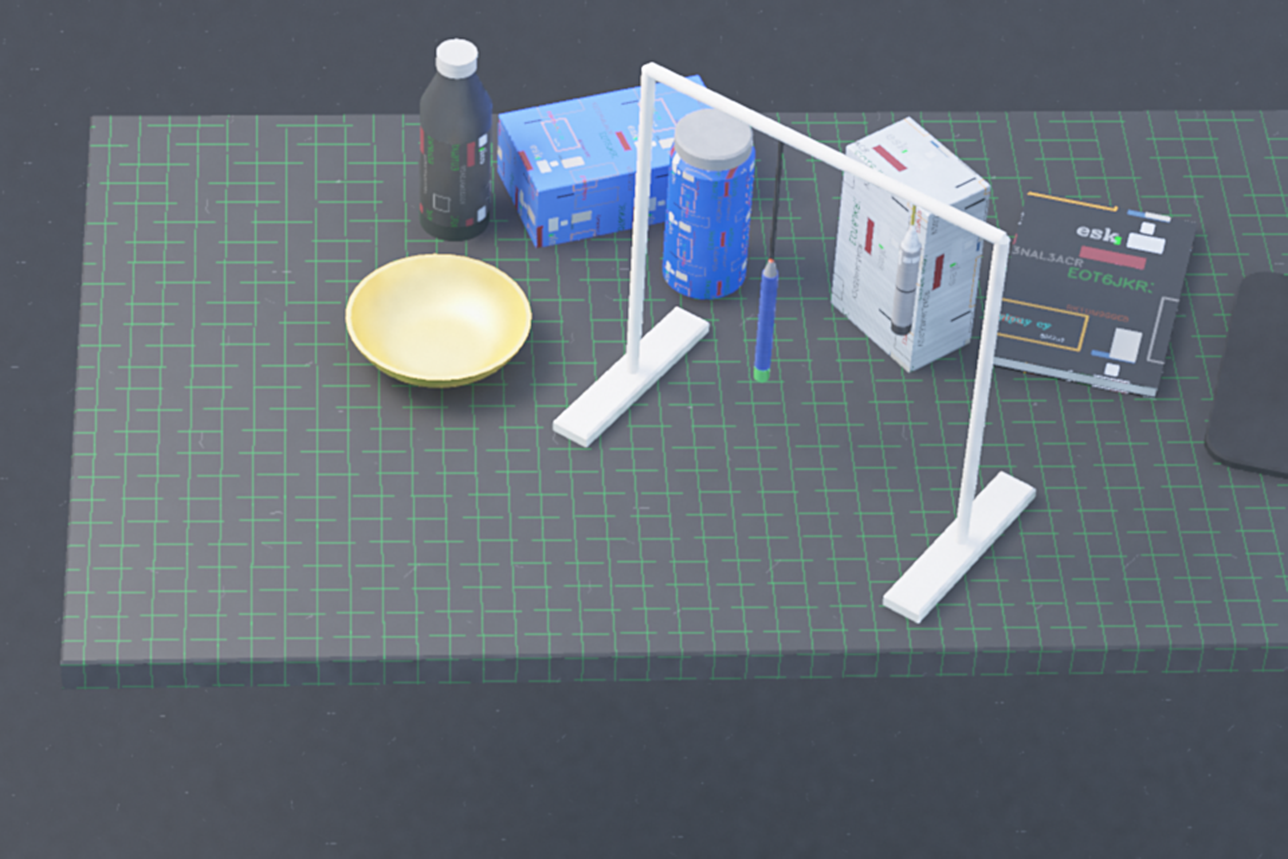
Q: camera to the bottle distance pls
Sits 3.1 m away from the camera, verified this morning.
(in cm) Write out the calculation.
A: Distance ~ 310.0 cm, as given
So the depth is 310.0 cm.
